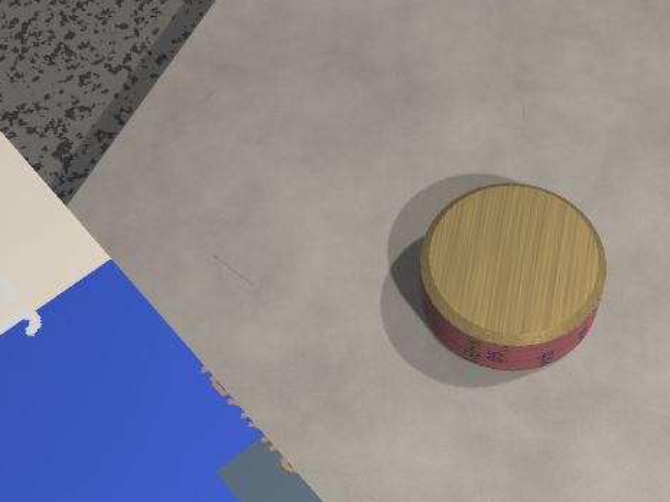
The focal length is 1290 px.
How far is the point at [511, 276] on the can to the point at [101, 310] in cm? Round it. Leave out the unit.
31
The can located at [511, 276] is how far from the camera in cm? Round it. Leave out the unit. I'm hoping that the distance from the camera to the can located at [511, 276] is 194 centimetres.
58
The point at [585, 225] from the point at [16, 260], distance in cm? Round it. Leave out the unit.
34
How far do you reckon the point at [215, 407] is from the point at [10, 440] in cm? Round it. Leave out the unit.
4
